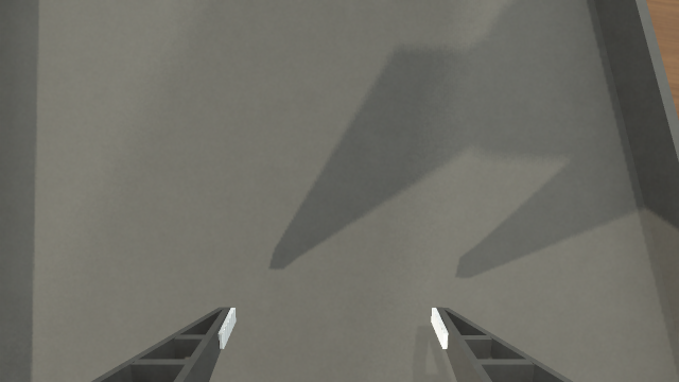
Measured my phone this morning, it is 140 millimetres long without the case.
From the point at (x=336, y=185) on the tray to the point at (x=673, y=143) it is 108 millimetres.
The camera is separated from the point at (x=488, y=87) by 155 millimetres.
